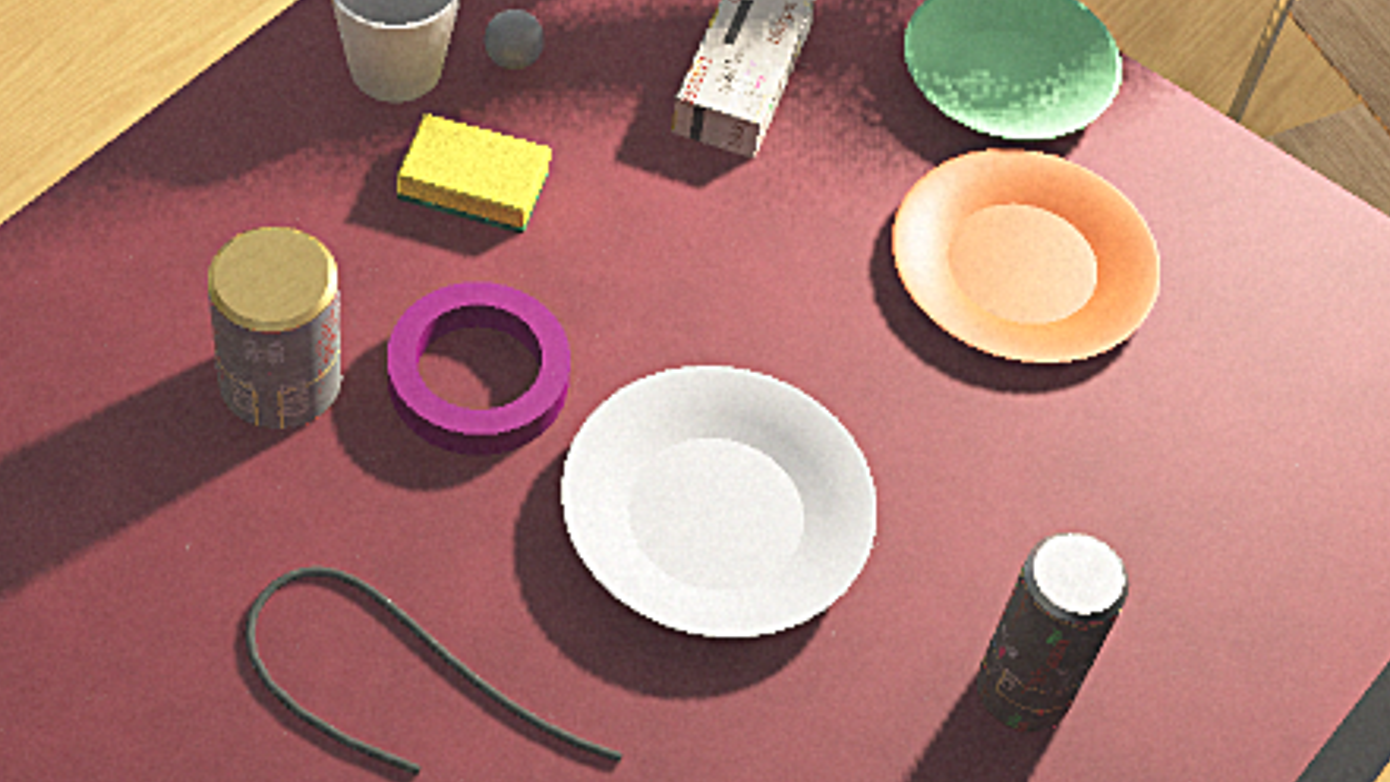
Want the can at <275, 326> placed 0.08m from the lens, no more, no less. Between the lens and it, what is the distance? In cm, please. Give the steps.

Actual size ≈ 12.2 cm
Edges: (274, 228), (274, 427)
Size in pixels = 427 − 228 = 199 px
Focal length ≈ 2370 px
Depth = focal length × actual size ÷ size in pixels = 2370 × 12.2 ÷ 199 = 145.3 cm
